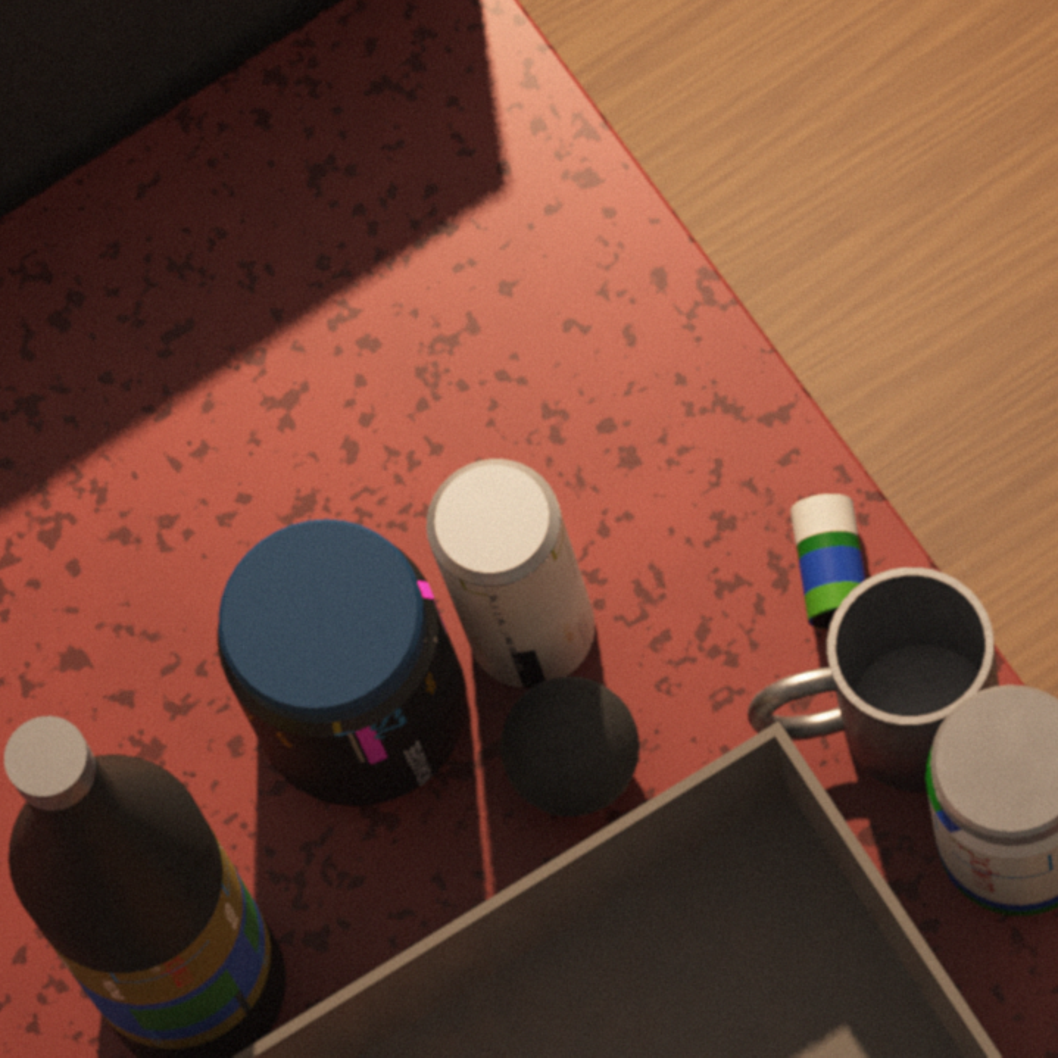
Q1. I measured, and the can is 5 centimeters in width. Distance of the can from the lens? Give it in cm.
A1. 205 centimeters

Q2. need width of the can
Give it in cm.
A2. 5 centimeters

